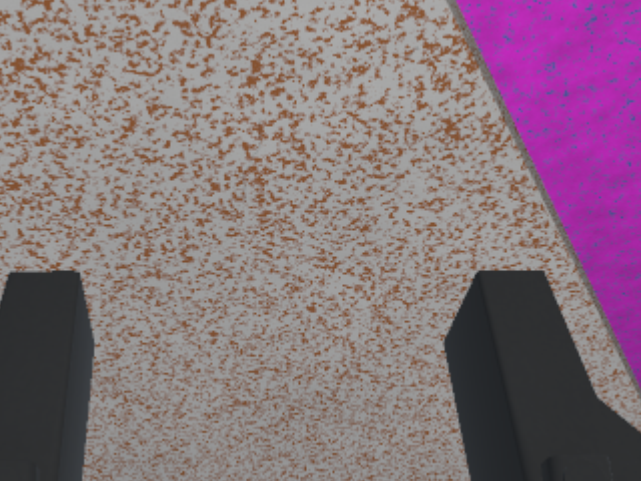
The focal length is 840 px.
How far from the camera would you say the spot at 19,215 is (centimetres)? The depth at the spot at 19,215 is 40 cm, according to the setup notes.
40 cm.
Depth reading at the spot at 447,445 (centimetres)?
67.9 cm.
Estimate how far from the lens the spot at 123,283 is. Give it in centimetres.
45.7 cm.
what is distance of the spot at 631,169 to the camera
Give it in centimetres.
205.8 cm.
